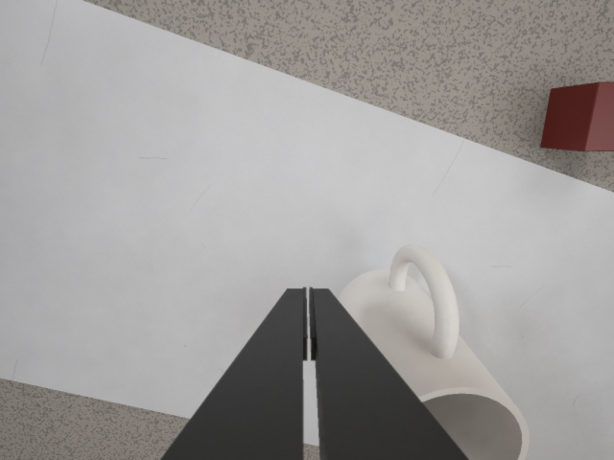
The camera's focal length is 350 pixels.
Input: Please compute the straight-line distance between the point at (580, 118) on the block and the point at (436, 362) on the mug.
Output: Roughly 16 centimetres
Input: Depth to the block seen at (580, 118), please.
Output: Roughly 19.4 centimetres
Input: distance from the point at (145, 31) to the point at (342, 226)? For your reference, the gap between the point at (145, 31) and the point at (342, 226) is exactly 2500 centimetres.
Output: 2500 centimetres can't be right. It looks like about 16.2 centimetres.
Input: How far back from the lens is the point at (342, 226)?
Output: Roughly 23.3 centimetres
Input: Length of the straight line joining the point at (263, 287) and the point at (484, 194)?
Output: Roughly 16.2 centimetres
